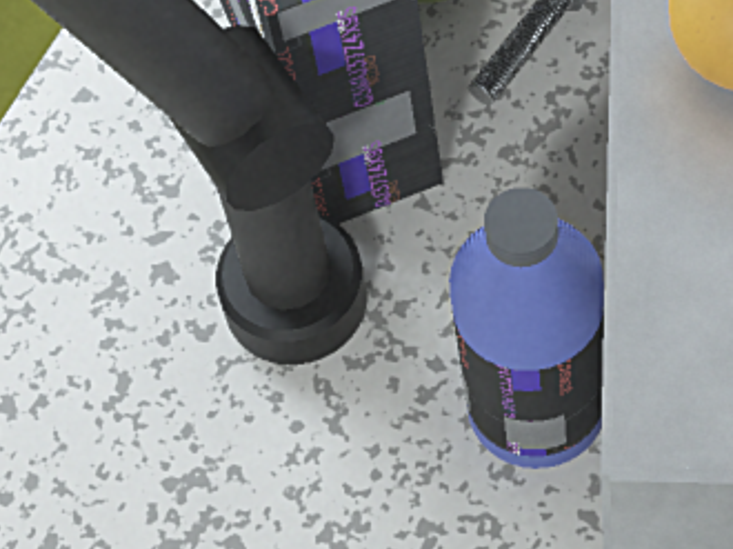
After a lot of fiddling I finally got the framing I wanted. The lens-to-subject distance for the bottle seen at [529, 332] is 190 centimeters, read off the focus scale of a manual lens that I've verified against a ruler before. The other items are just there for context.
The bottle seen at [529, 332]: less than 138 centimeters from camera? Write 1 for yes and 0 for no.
0
